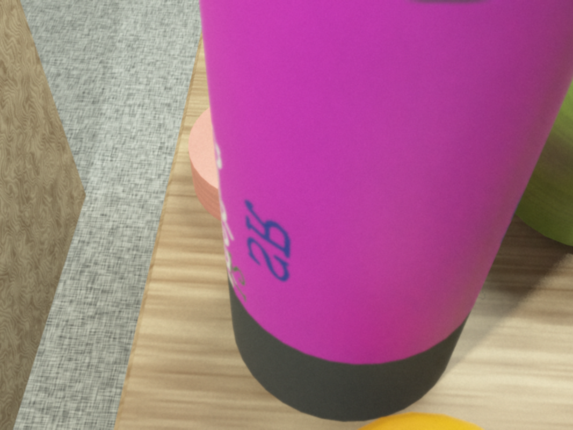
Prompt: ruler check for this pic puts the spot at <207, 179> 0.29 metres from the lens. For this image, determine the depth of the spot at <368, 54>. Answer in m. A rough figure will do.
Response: That's 0.12 metres.

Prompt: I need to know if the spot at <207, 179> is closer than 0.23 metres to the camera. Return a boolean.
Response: False

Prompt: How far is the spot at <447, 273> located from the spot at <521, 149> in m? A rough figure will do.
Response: 0.04 metres

